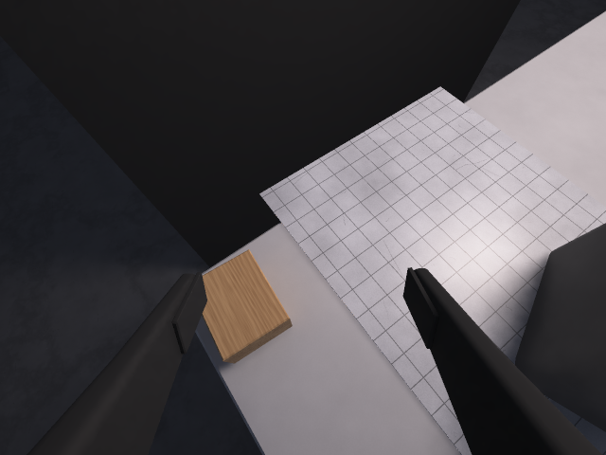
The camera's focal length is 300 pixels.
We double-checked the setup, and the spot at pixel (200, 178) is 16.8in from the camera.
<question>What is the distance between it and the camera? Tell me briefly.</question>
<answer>You said it's 16.8in.</answer>
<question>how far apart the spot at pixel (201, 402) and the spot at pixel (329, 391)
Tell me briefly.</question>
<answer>19.2in</answer>
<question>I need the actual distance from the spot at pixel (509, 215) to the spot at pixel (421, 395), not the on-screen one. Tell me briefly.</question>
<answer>It comes to 4.9in.</answer>
